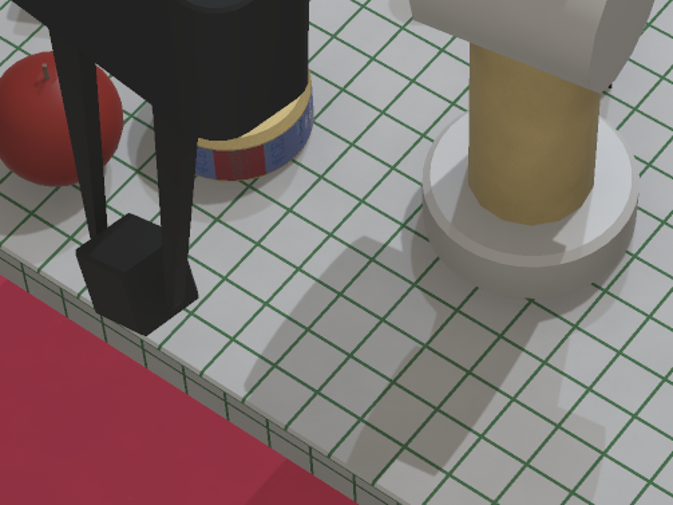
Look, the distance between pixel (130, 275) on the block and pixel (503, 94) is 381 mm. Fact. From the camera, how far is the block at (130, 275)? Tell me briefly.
The depth is 872 mm.
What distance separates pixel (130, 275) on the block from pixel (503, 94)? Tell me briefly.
381 mm, going by the figure you gave.
